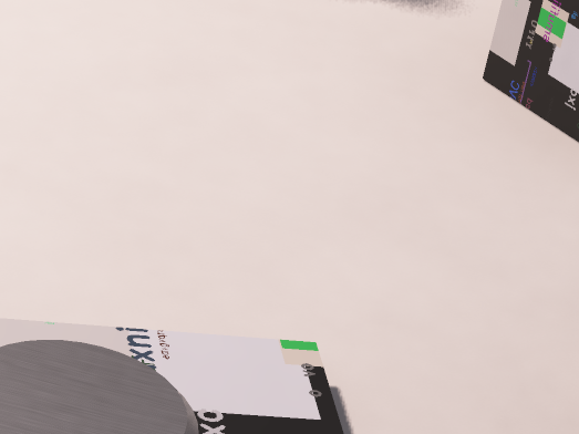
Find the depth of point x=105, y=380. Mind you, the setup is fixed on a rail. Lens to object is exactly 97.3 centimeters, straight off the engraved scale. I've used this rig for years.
97.3 centimeters
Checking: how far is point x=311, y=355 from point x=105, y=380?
around 26.1 centimeters
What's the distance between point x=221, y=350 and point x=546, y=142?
around 32.3 centimeters
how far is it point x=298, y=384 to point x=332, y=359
around 5.6 centimeters
